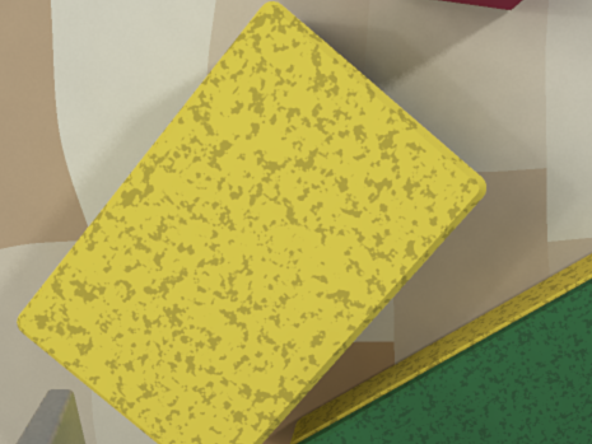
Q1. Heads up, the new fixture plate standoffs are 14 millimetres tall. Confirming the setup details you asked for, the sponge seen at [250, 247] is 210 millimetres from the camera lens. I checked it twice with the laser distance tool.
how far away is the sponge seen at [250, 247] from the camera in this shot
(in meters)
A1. 0.21

